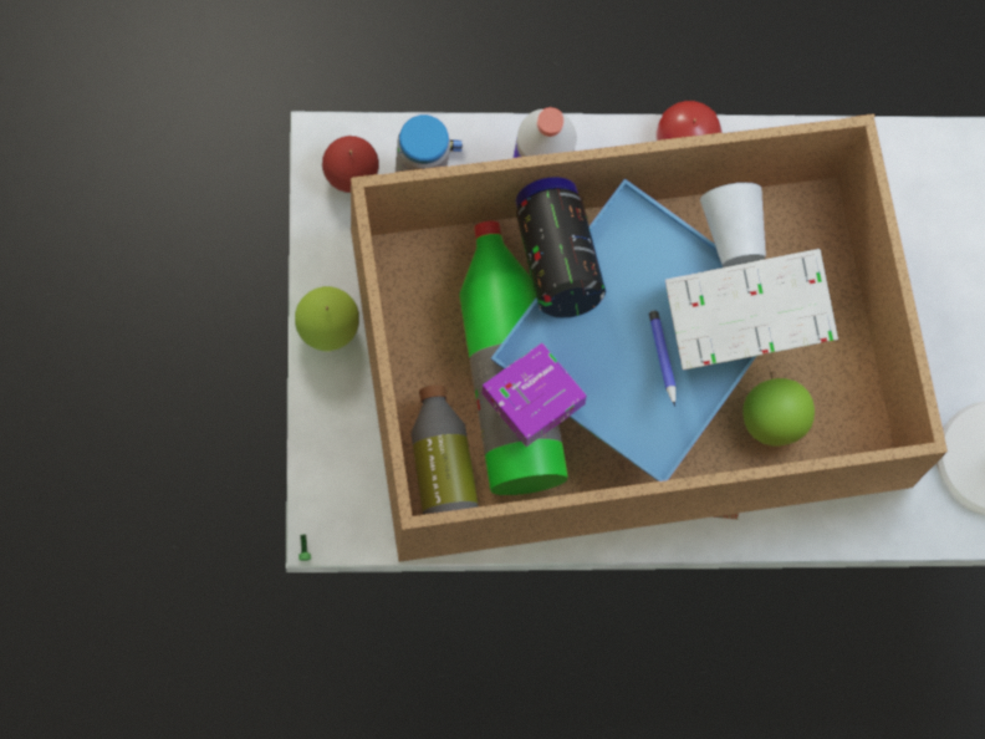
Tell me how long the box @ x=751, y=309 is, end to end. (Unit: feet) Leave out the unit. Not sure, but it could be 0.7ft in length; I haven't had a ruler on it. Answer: 0.6
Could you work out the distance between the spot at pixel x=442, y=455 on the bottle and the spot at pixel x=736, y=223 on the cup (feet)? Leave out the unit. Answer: 1.4
